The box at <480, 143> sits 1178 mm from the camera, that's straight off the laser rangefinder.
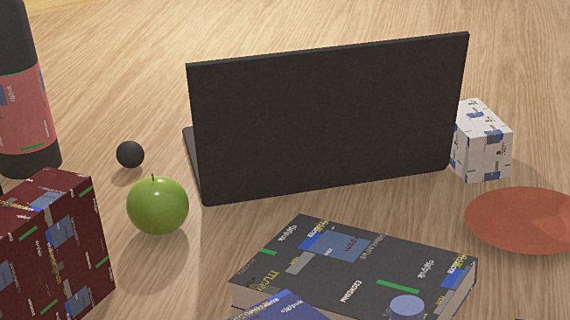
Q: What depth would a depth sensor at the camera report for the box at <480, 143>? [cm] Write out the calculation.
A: Distance from the camera ≈ 117.8 cm (as stated)
So the depth is 117.8 cm.
